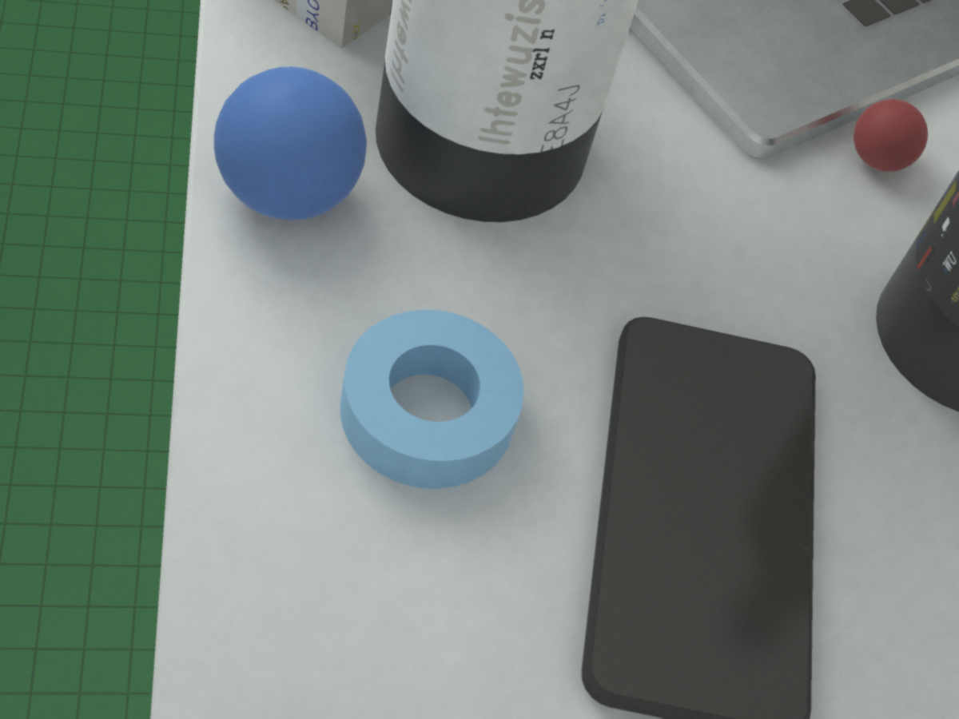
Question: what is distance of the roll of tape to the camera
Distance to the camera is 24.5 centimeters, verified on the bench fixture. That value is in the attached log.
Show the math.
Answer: Depth ≈ 24.5 cm, as given
Answer: 24.5 cm
